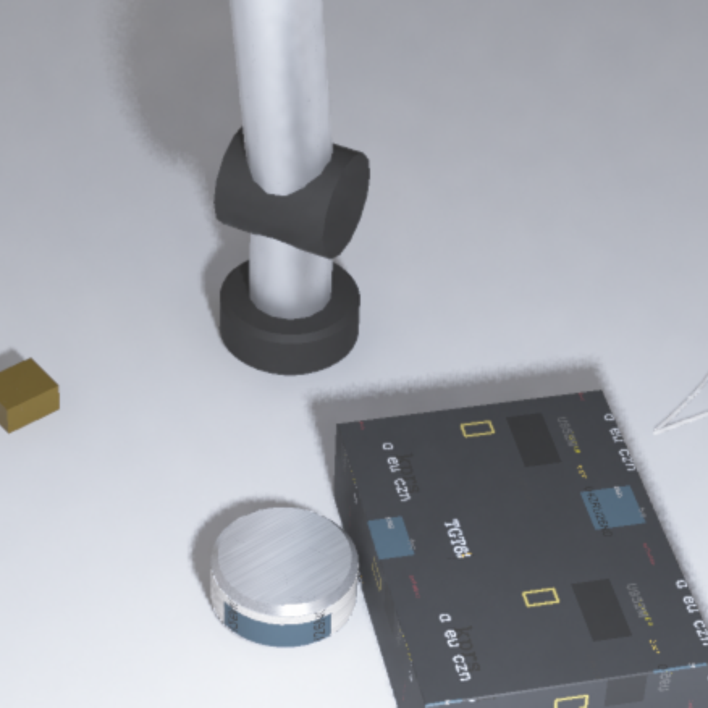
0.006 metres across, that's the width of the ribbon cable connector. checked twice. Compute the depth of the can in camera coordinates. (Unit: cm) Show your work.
Physical size ≈ 8.3 cm
Edge pixels: (210, 577), (356, 577)
Size in the image = 356 − 210 = 146 px
Focal length ≈ 2580 px
Depth = focal length × physical size / size in the image = 2580 × 8.3 / 146 = 146.7 cm
